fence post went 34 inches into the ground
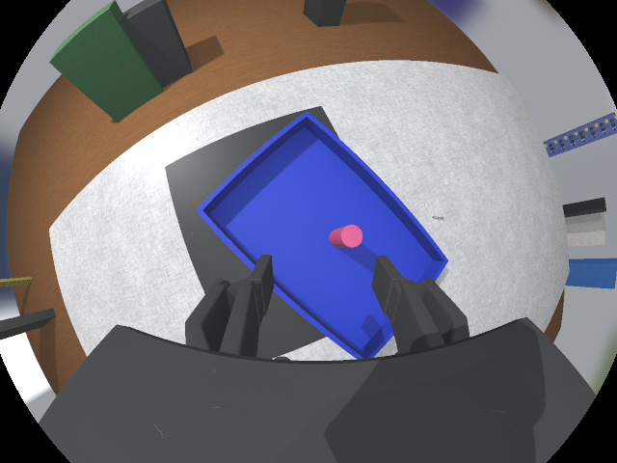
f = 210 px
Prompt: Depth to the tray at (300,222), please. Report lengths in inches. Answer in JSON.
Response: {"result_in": 10.9}

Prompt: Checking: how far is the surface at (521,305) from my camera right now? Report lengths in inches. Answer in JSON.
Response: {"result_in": 13.3}

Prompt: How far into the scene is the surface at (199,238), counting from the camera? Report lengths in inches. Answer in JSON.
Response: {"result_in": 10.3}

